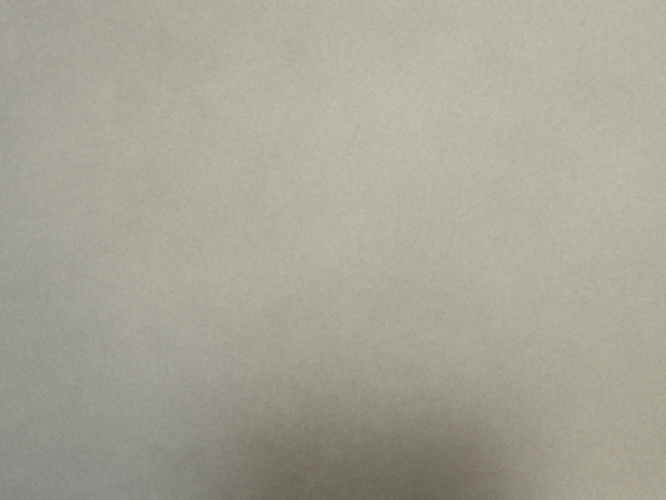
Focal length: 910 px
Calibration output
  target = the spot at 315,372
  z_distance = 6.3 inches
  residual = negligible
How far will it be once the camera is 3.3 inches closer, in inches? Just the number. 3
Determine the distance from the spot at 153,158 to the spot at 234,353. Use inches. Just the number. 1.4
